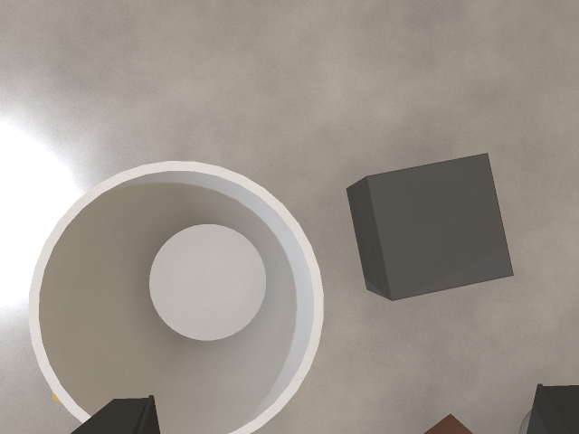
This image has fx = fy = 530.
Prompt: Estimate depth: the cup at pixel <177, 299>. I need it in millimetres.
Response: 251

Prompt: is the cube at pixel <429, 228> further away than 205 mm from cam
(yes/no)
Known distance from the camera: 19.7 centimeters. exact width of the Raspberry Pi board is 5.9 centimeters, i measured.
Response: no

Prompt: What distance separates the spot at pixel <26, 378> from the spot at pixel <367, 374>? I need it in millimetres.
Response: 152

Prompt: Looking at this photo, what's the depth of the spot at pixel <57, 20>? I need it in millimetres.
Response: 240

